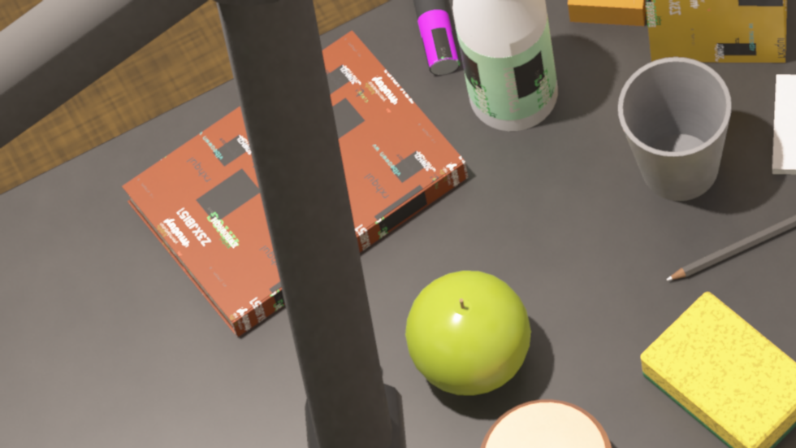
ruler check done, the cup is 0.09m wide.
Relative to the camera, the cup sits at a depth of 3.12m.
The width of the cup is 0.09m.
